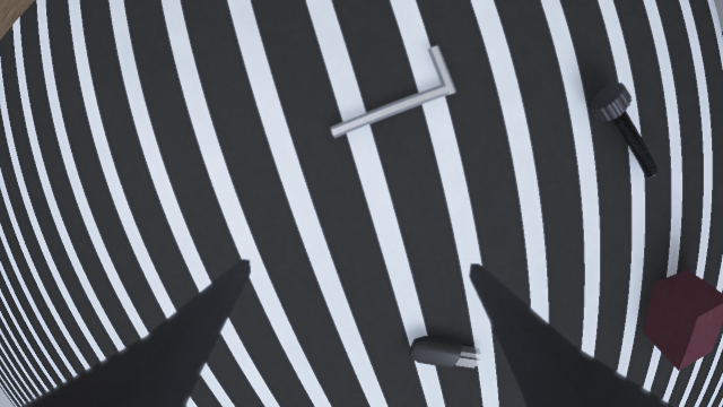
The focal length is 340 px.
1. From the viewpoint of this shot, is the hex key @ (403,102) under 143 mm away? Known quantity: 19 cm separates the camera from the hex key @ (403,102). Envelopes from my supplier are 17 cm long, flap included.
no
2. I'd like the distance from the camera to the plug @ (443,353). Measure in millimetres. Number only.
226
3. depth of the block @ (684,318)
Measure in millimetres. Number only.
177
